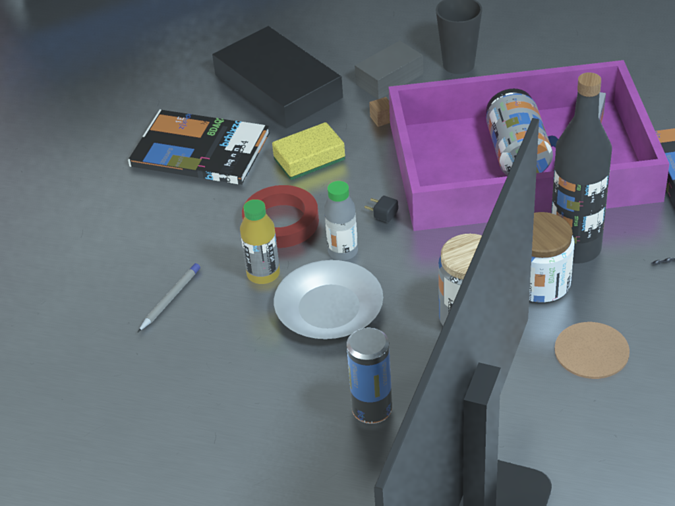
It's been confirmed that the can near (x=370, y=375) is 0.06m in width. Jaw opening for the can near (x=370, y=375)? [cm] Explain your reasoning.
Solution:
Actual size = 6.0 cm (as stated)
No estimate is needed, so the answer is 6.0 cm.
